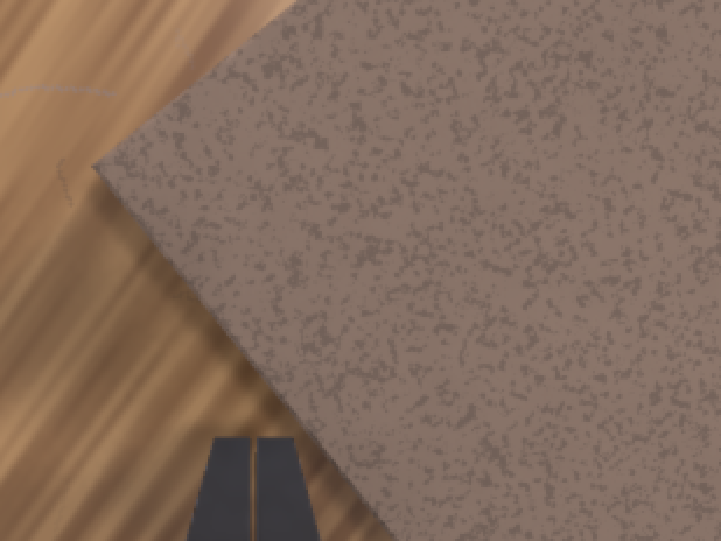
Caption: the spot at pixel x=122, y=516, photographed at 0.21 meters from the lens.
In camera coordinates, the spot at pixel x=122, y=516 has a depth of 0.21 meters.
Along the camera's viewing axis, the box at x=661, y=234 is 0.19 meters out.
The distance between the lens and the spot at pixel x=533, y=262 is 0.19 meters.
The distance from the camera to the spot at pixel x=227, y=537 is 0.13 meters.
